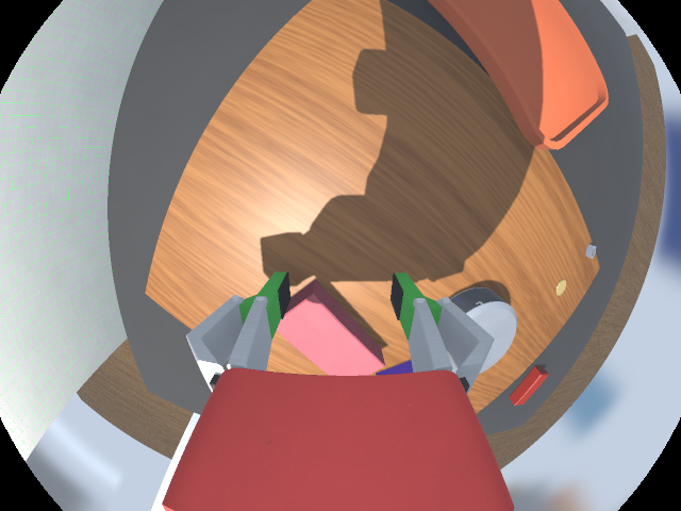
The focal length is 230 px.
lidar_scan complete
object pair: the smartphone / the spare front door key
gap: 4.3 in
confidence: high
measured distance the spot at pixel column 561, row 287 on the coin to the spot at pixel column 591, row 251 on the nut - 2.6 in
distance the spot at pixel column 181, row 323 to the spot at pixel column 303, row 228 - 6.5 in
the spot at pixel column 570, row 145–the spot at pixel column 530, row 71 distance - 3.5 in
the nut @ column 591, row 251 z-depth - 6.7 in
